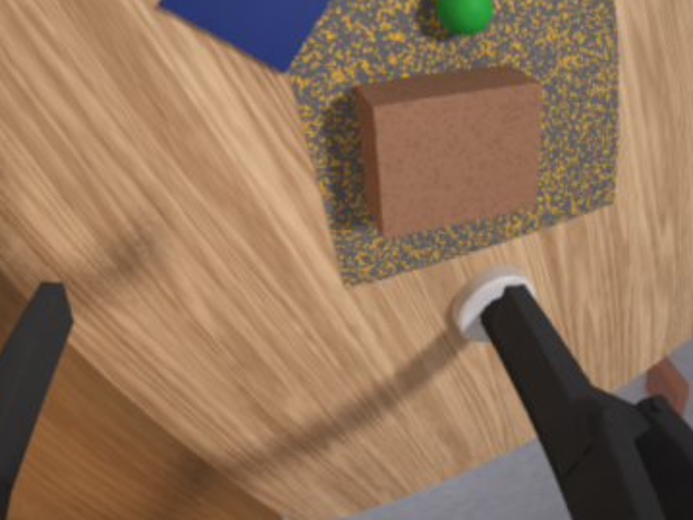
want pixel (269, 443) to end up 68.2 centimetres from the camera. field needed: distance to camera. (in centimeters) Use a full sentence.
In camera coordinates, pixel (269, 443) has a depth of 60.5 cm.
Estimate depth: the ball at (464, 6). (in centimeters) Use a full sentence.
The range from the camera to the ball at (464, 6) is 30.3 cm.
